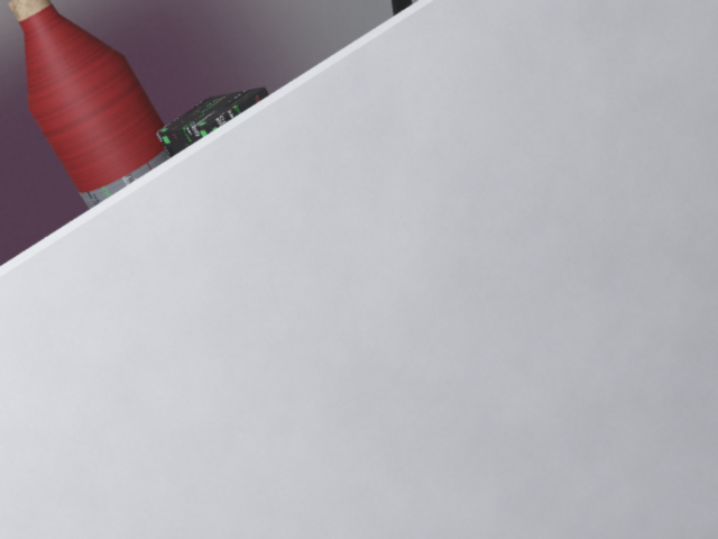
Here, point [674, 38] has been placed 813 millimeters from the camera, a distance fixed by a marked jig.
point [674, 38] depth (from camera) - 813 millimeters
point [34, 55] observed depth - 1092 millimeters
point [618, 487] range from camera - 832 millimeters
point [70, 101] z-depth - 1083 millimeters
